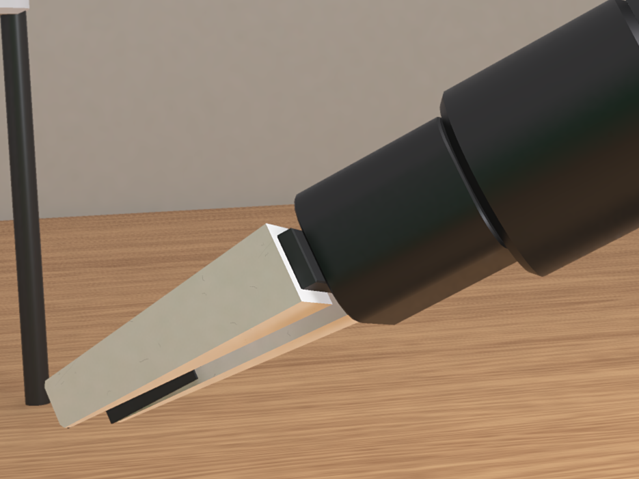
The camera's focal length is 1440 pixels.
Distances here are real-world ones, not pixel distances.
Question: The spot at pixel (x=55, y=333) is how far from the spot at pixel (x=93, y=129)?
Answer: 174.3 cm.

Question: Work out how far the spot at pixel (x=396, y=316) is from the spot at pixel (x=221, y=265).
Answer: 6.5 cm.

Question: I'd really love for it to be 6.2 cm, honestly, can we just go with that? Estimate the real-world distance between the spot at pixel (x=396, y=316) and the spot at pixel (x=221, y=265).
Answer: 6.5 cm.

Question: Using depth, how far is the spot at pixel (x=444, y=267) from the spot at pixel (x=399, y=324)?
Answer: 155.7 cm.

